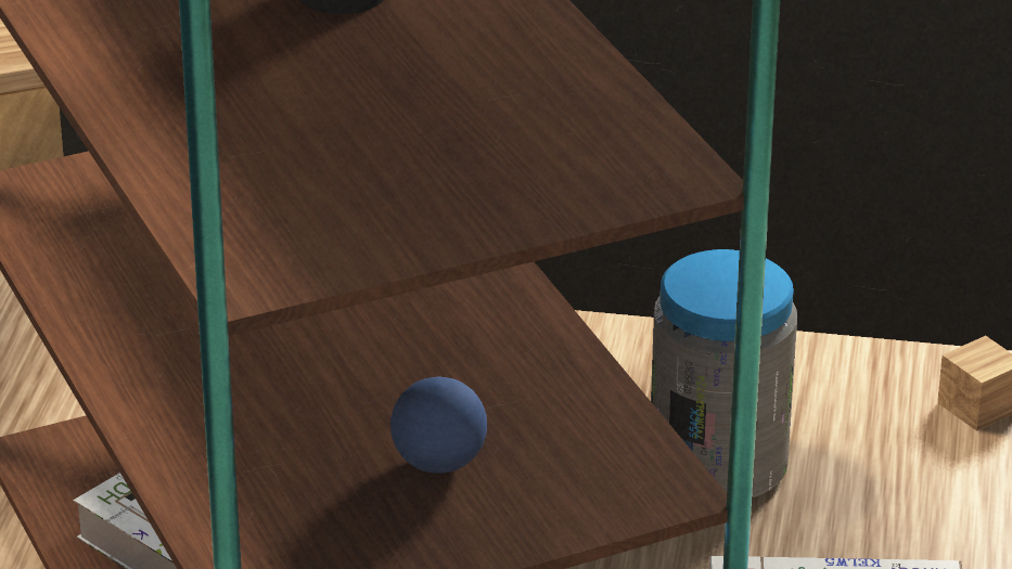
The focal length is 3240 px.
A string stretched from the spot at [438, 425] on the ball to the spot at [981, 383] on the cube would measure 0.47 meters.
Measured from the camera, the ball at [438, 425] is 1.55 meters away.
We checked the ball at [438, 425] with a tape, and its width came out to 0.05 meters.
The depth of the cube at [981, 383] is 2.1 meters.
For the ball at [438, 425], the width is 0.05 meters.
